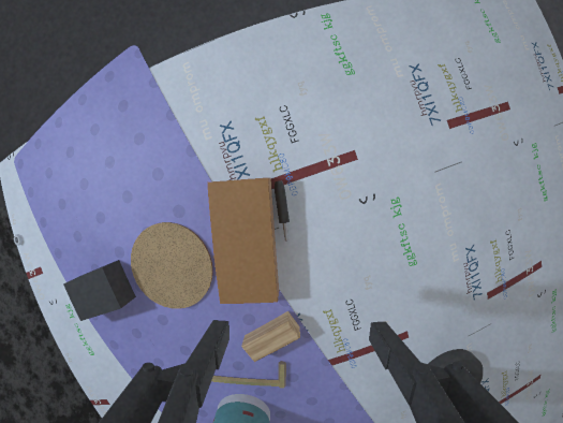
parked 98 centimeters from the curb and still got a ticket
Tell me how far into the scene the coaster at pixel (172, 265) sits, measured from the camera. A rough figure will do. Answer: 30 centimeters
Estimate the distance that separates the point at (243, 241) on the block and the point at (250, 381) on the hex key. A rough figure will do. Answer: 17 centimeters
